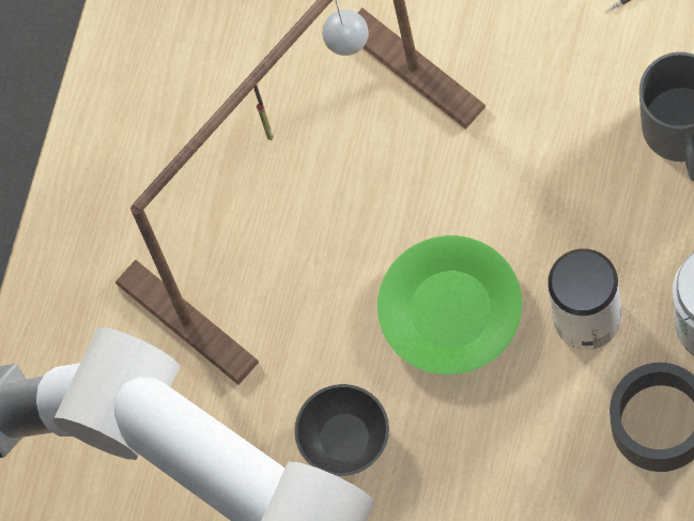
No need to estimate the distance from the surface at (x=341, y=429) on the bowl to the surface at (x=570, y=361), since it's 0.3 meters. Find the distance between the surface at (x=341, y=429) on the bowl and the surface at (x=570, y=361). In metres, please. 0.3
